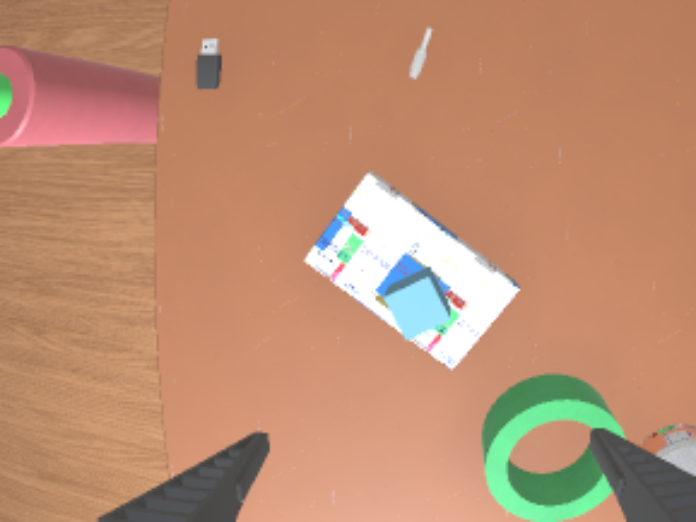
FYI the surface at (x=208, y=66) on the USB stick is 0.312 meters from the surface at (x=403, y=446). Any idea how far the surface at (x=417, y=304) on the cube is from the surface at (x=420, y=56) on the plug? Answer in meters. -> 0.16 meters
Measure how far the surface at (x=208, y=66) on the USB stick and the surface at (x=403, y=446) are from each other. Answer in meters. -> 0.312 meters
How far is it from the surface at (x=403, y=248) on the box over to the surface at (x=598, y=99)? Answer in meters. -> 0.167 meters
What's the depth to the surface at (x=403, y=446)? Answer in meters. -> 0.417 meters
